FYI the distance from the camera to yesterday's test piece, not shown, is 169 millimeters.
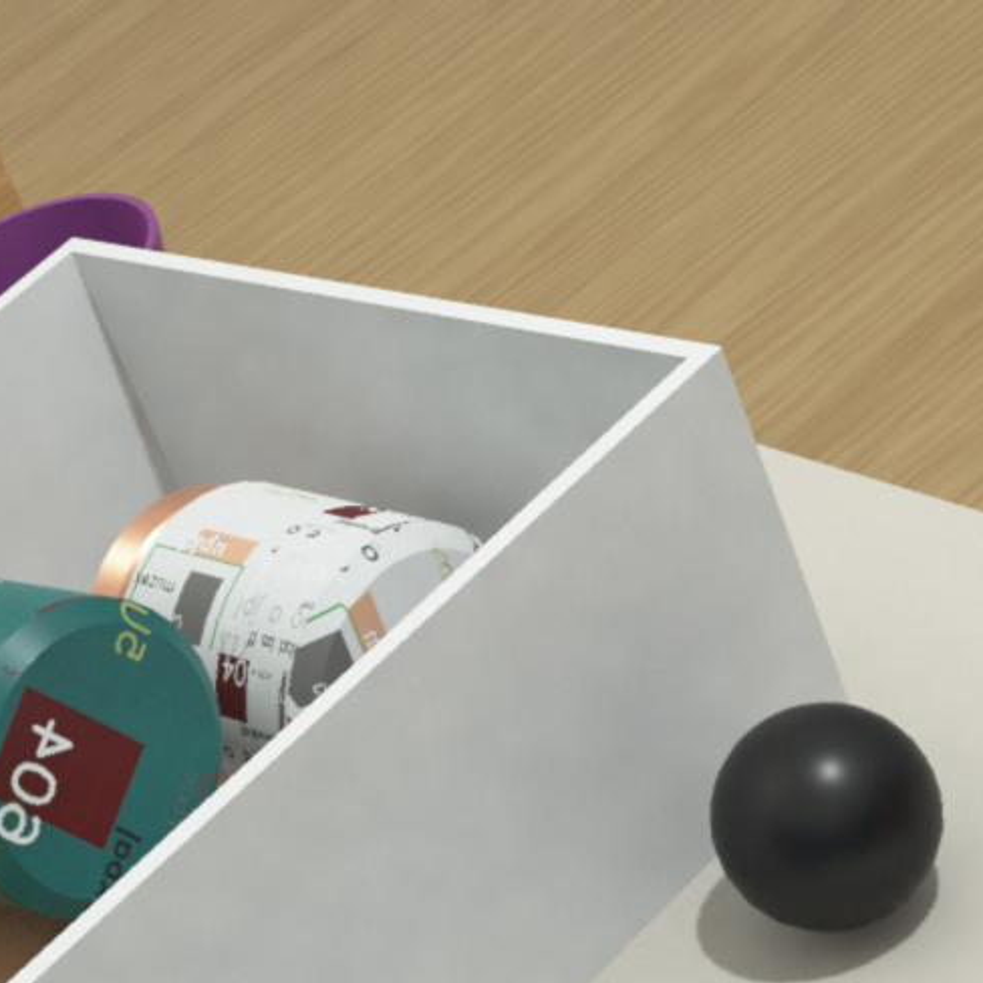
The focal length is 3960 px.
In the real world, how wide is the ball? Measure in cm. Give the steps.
Distance ≈ 96.1 cm
Edge pixels: (710, 816), (941, 816)
Size in pixels = 941 − 710 = 231 px
Real size = distance × size in pixels / focal length = 96.1 × 231 / 3960 = 5.6 cm
